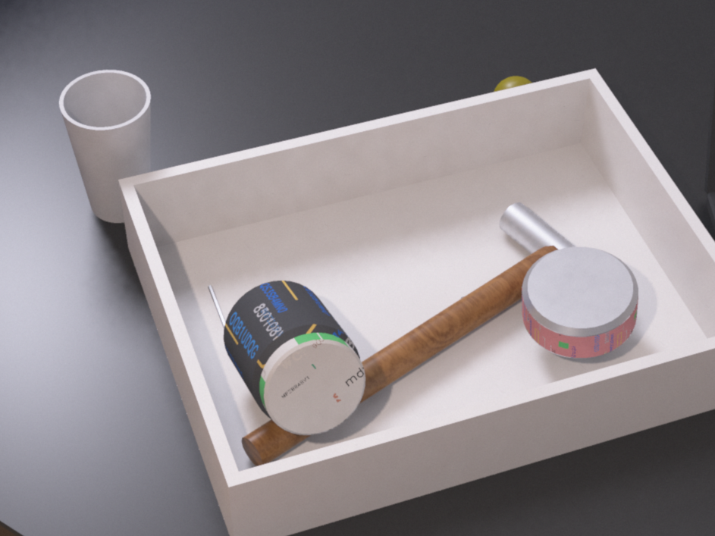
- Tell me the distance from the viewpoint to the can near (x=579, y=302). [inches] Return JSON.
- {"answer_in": 45.7}
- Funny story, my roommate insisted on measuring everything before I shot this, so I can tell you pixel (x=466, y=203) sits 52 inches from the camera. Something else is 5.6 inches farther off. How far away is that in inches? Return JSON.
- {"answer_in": 57.6}
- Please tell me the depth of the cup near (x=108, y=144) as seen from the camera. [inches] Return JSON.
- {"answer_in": 48.6}
